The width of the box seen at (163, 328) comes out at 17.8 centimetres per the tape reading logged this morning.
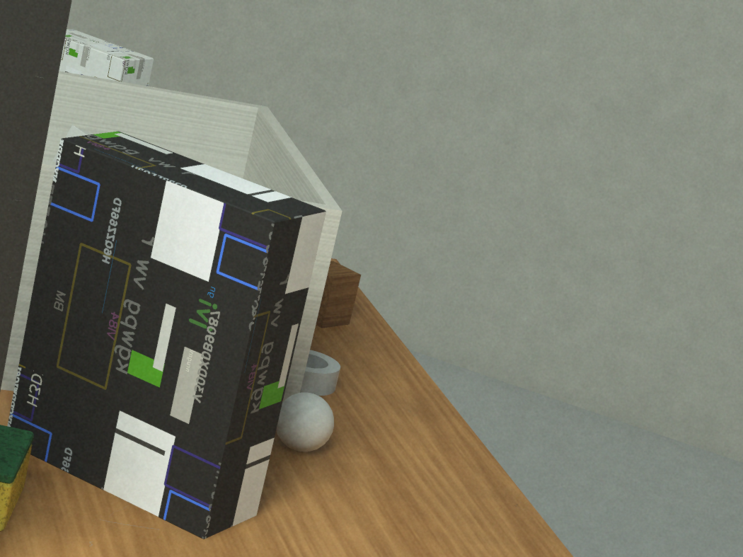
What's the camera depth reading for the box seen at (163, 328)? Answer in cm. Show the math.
True size: about 17.8 cm, as given
Opposite edges: (29, 305), (290, 364)
Size in pixels = sqrt((290 - 29)^2 + (364 - 305)^2) = 268 px
Focal length: about 1900 px
Depth = focal length * true size / size in pixels = 1900 * 17.8 / 268 = 126.2 cm
